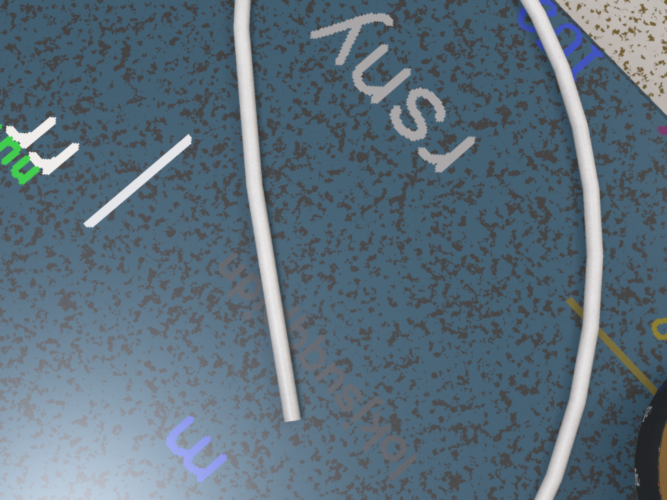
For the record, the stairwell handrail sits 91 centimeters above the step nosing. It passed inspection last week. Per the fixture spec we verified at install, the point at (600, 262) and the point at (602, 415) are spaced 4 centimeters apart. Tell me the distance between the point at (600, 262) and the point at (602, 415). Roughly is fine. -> 4 centimeters
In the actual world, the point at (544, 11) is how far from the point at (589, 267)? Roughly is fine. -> Roughly 7 centimeters
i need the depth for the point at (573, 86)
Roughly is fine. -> Roughly 31 centimeters
